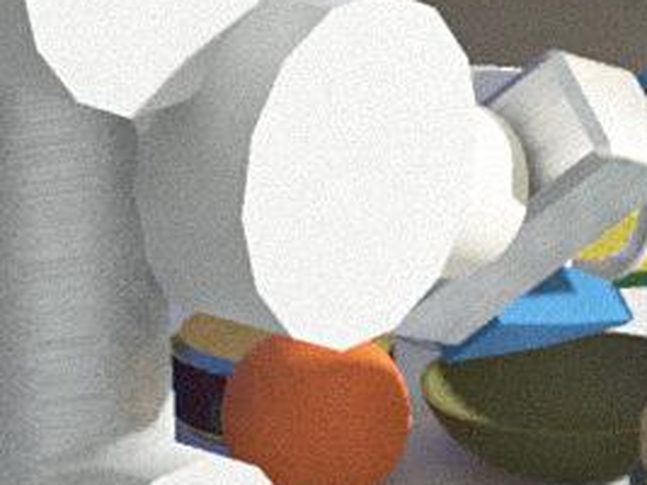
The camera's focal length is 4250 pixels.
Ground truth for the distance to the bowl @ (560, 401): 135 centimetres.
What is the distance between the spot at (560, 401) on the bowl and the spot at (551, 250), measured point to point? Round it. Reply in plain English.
The straight-line distance between the spot at (560, 401) on the bowl and the spot at (551, 250) is 24 centimetres.
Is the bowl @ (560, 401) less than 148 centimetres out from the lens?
Yes
